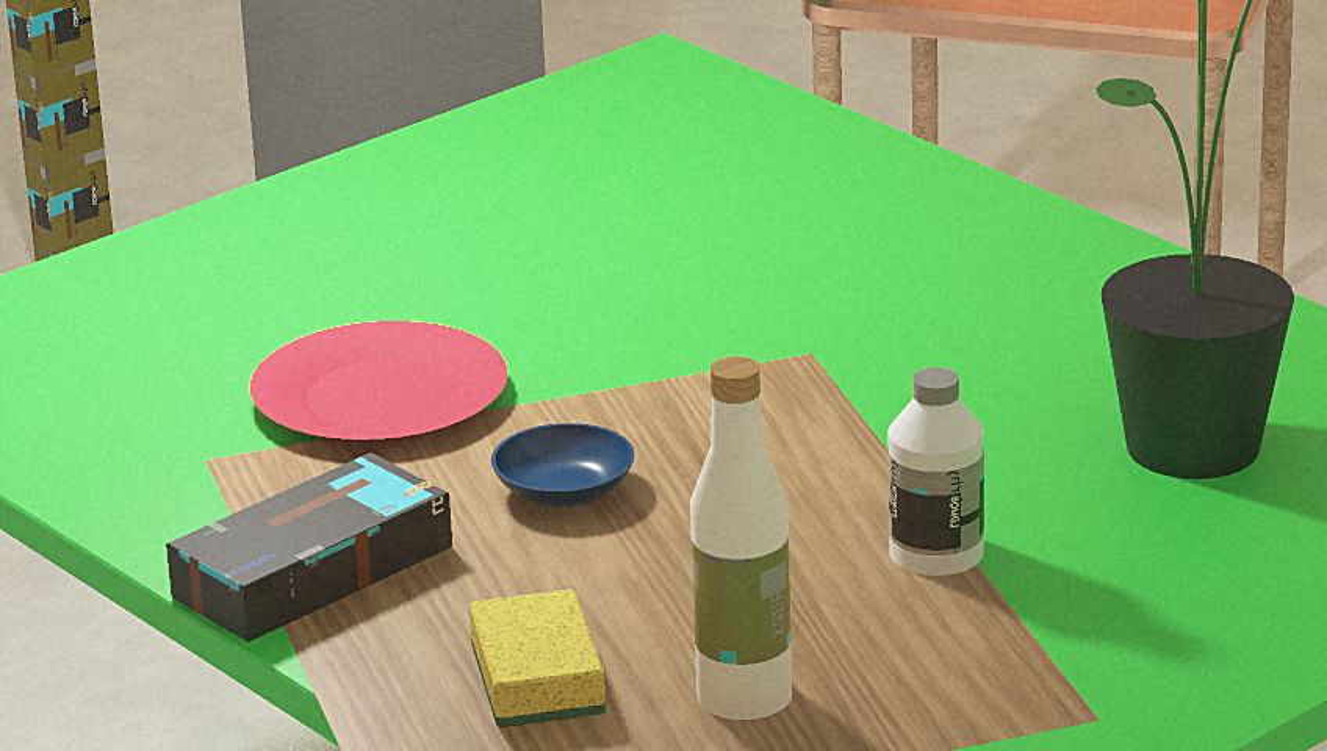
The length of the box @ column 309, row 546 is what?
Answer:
Probably 0.6ft.
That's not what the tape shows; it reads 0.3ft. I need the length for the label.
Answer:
0.3ft end to end.
